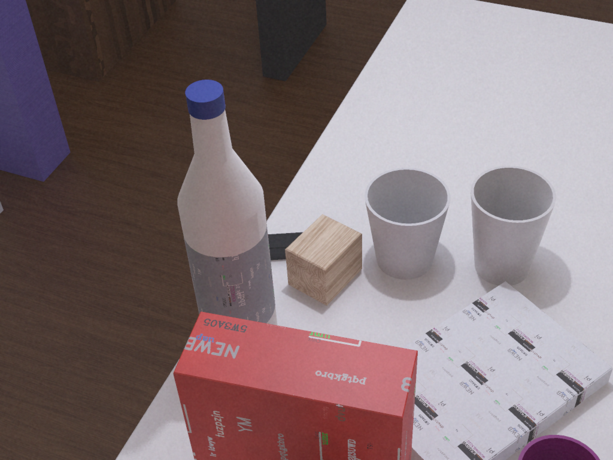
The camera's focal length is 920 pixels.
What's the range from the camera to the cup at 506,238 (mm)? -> Around 903 millimeters.
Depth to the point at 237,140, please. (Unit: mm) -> I'd estimate 2458 millimeters.
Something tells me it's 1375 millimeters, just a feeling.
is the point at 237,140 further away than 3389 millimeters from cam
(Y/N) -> N
